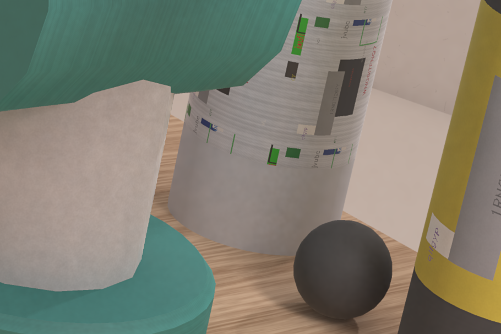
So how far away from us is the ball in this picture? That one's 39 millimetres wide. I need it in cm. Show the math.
Physical size ≈ 3.9 cm (as stated)
Edge pixels: (293, 269), (392, 269)
Size in the image = 392 - 293 = 99 px
Focal length ≈ 2230 px
Depth = focal length × physical size / size in the image = 2230 × 3.9 / 99 = 87.8 cm
